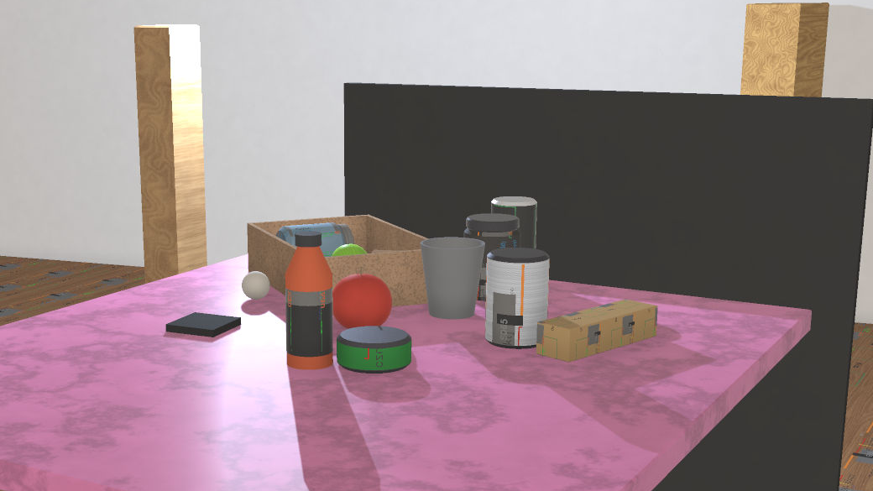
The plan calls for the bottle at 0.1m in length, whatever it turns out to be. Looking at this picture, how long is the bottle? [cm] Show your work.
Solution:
Depth ≈ 141.3 cm
Edge pixels: (307, 231), (310, 369)
Size in pixels = √((310 − 307)² + (369 − 231)²) = 138 px
Focal length ≈ 1270 px
Physical size = depth × size in pixels / focal length = 141.3 × 138 / 1270 = 15.4 cm
